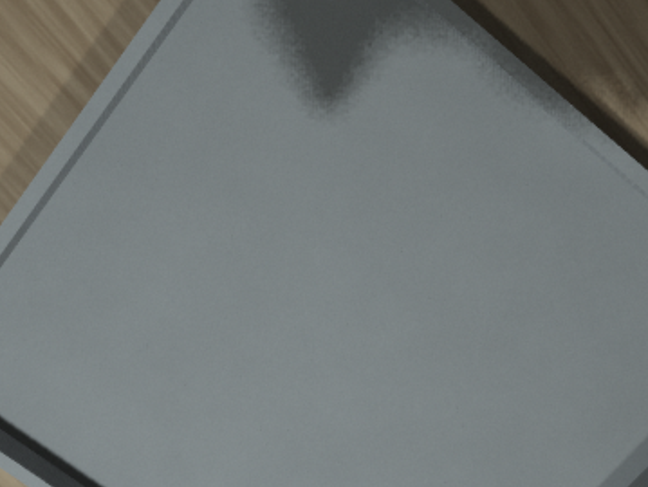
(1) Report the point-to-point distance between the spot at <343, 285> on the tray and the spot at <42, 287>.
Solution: 4.2 inches.
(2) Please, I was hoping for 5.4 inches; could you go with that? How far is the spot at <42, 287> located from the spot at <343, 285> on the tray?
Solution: 4.2 inches.
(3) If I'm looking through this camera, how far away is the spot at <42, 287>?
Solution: 10 inches.
